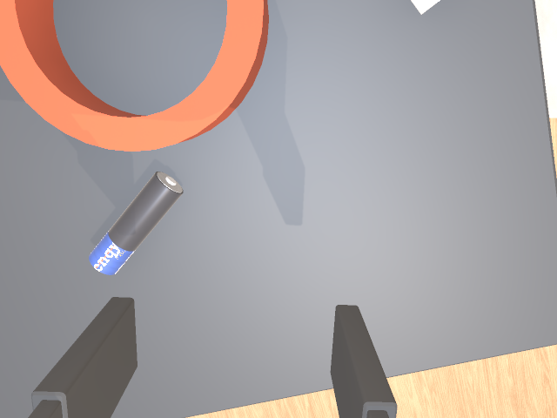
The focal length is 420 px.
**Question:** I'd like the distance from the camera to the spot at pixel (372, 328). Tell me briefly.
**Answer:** Estimated at 19.8 cm.

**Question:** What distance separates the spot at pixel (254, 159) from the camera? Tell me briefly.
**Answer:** Maybe 18.2 cm.

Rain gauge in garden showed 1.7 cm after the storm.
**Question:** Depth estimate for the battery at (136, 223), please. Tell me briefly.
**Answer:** 17.7 cm from the camera.

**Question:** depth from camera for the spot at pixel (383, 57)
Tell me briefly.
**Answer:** Close to 17 cm.

